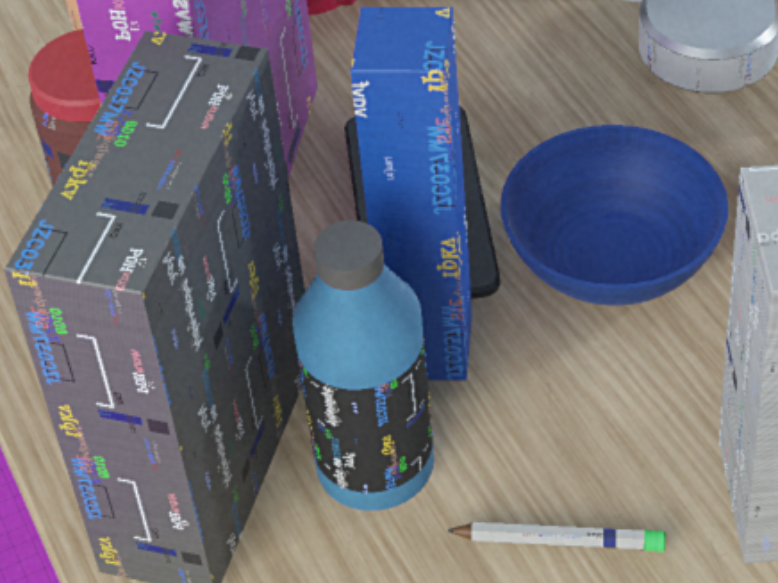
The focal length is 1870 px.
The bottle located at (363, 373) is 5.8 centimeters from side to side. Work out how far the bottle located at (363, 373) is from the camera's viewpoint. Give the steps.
True size = 5.8 cm (your figure)
Opposite edges: (300, 372), (426, 358)
Apparent size = √((426 - 300)² + (372 - 358)²) = 127 px
Distance from the camera = focal length · true size / apparent size = 1870 · 5.8 / 127 = 85.4 cm
